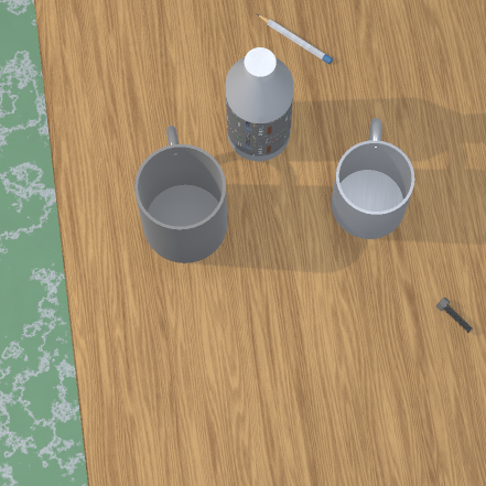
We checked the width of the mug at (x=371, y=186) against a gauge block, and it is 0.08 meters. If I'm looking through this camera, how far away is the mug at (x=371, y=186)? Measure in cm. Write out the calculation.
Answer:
Physical size ≈ 8.0 cm (given)
Endpoints: (337, 167), (411, 192)
Size in pixels = √((411 − 337)² + (192 − 167)²) = 78 px
Focal length ≈ 1380 px
Distance from the camera = focal length × physical size / size in pixels = 1380 × 8.0 / 78 = 141.5 cm
